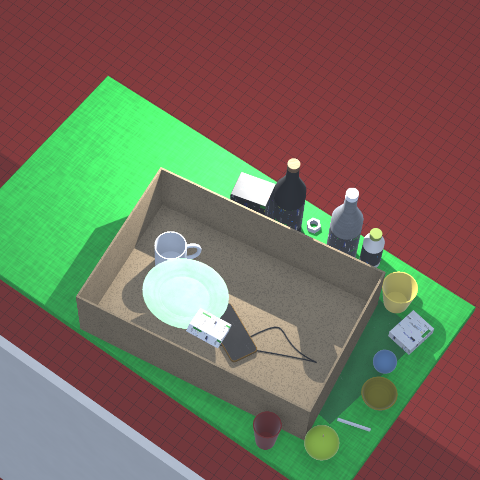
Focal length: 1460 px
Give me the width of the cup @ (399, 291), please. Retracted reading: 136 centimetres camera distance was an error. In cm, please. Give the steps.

Distance ≈ 352.2 cm
Endpoints: (382, 292), (417, 292)
Span in pixels = 417 − 382 = 35 px
Actual span = distance × span in pixels / focal length = 352.2 × 35 / 1460 = 8.4 cm
